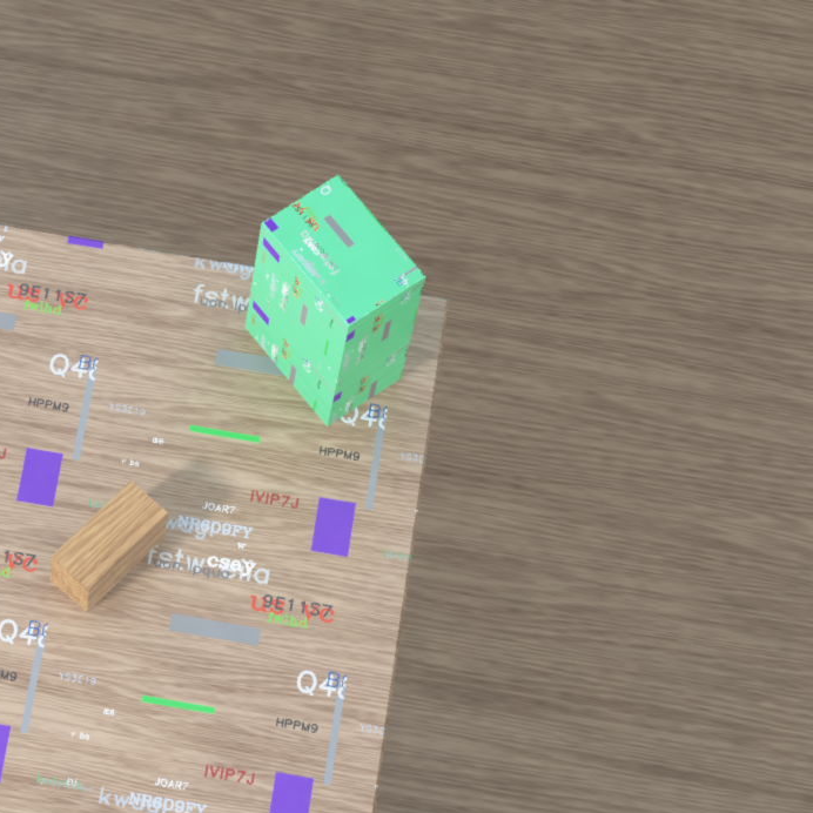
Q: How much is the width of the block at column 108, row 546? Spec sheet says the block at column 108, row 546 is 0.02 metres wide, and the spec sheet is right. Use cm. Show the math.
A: Physical size = 2.0 cm (from the question)
So the width is 2.0 cm.
